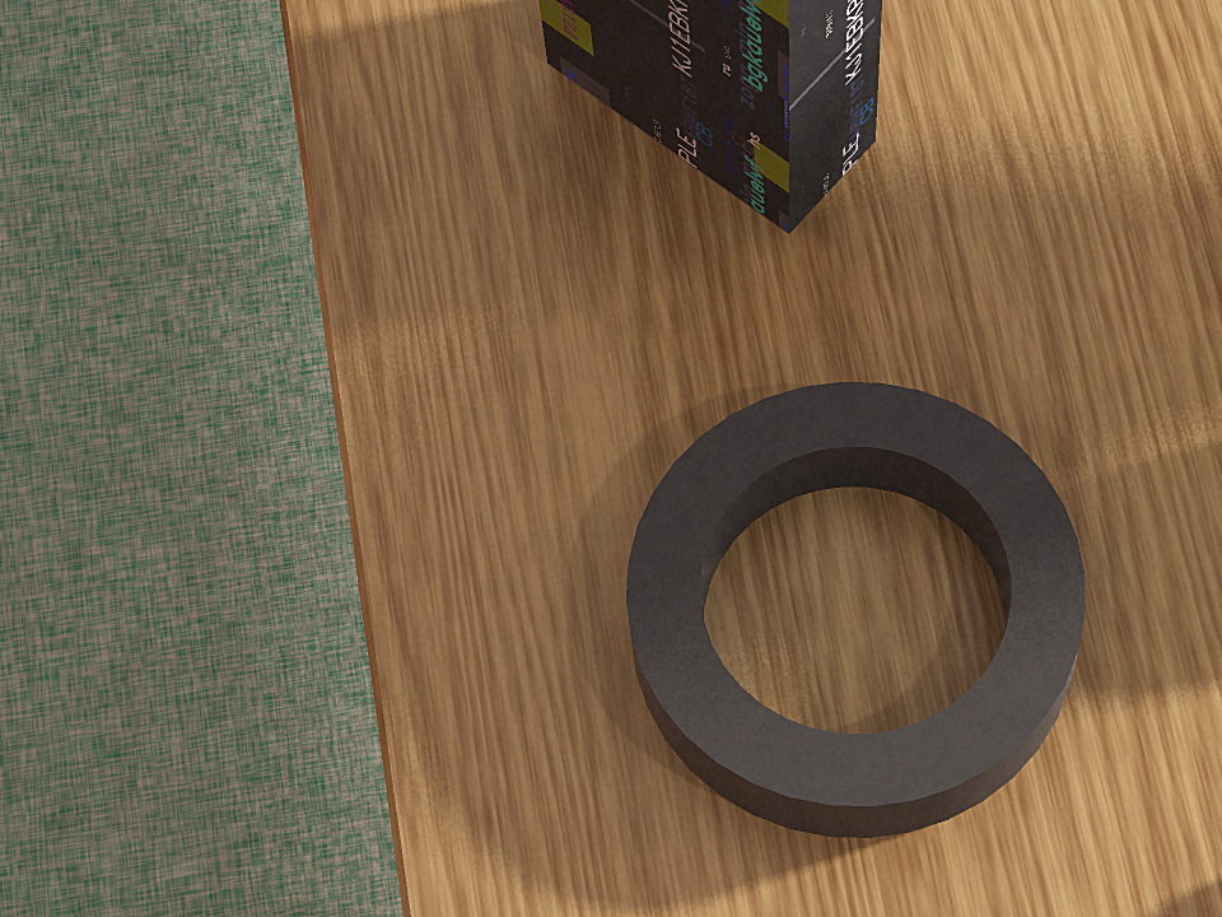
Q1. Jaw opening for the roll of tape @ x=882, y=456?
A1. 111 millimeters

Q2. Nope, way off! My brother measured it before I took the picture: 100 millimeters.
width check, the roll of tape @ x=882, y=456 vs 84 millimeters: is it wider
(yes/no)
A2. yes

